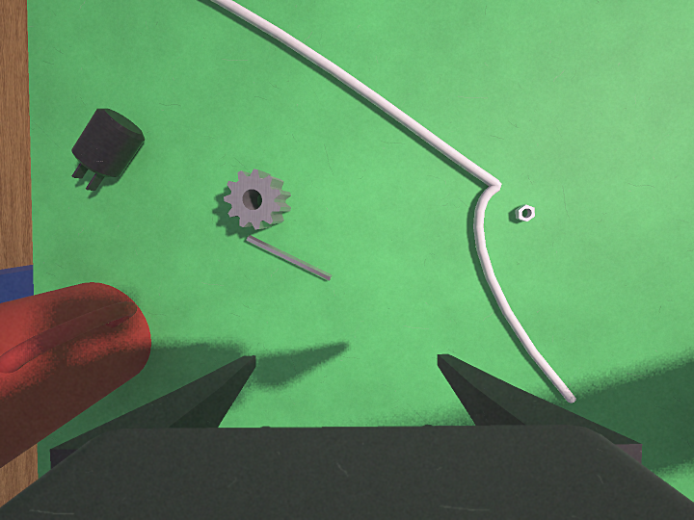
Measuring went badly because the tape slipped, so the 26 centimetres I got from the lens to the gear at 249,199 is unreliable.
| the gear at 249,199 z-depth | 19 centimetres |
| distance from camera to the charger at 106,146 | 19 centimetres |
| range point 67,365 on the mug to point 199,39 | 23 centimetres |
